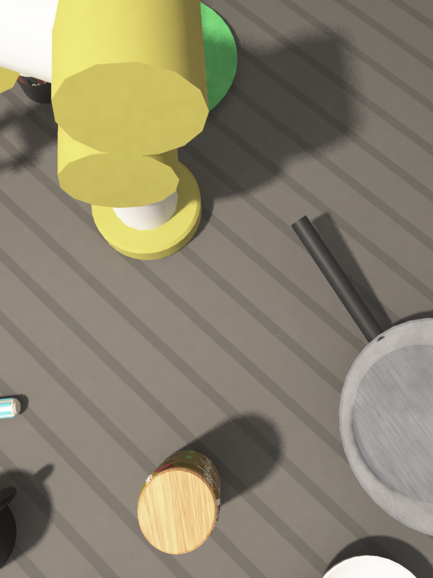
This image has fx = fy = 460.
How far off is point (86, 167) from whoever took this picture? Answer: 39.2cm
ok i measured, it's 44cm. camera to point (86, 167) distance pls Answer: 44cm
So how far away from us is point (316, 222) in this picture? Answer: 70.4cm
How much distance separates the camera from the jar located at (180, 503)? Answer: 47.2cm
